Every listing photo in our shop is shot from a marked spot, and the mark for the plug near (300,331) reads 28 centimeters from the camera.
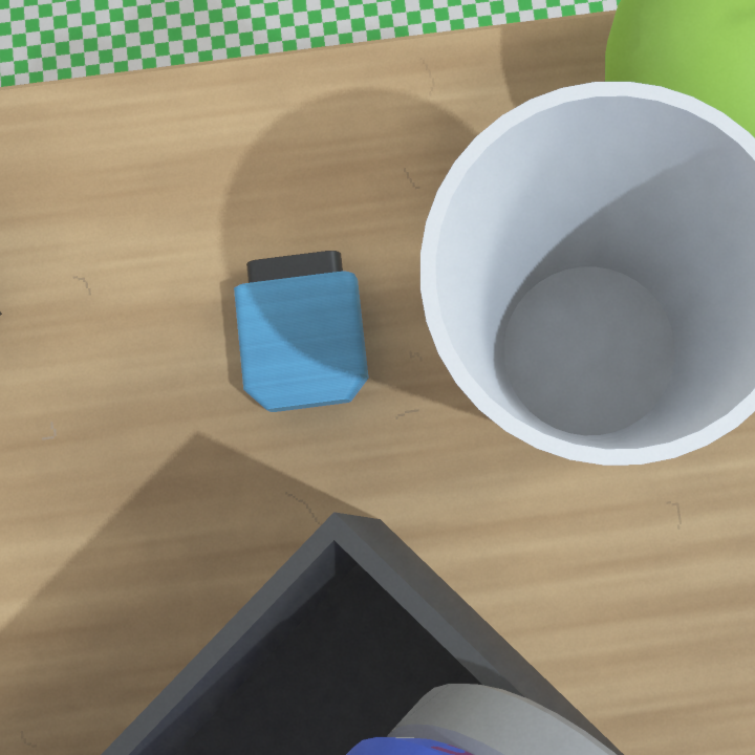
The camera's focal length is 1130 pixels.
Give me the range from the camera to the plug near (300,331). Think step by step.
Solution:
Depth ≈ 28.0 cm (from the question)
So the depth is 28.0 cm.
